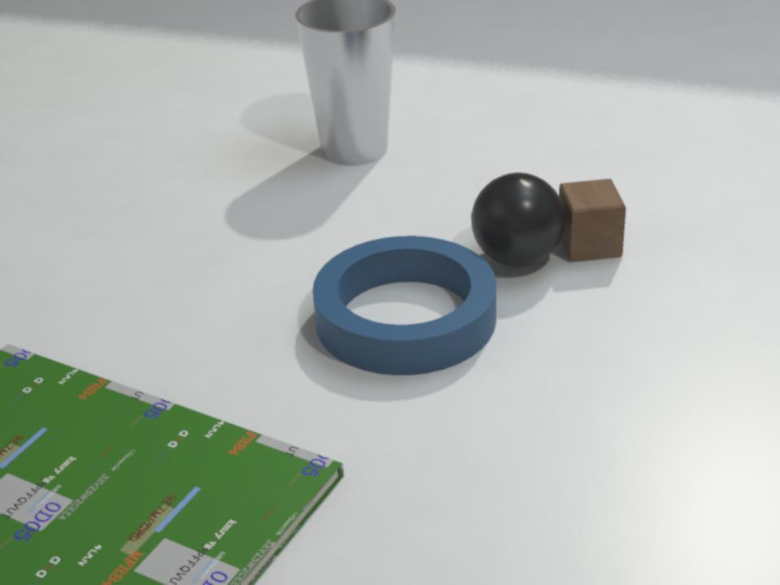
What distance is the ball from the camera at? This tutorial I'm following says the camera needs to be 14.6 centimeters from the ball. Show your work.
Real size ~ 5.5 cm
Edge pixels: (471, 219), (565, 219)
Size in the image = 565 - 471 = 94 px
Focal length ~ 1290 px
Depth = focal length * real size / size in the image = 1290 * 5.5 / 94 = 75.5 cm
